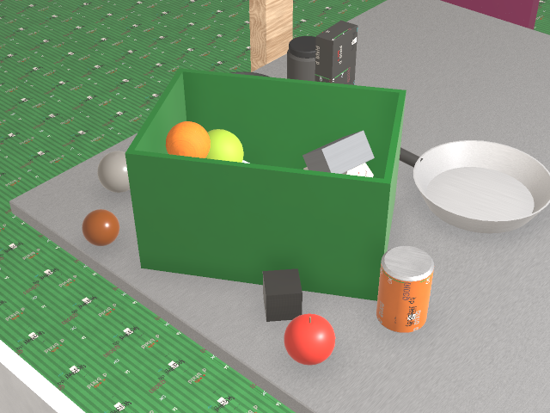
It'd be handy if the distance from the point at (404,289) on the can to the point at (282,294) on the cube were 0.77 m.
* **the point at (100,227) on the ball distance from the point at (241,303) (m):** 0.26
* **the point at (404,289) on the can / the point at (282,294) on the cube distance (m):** 0.18
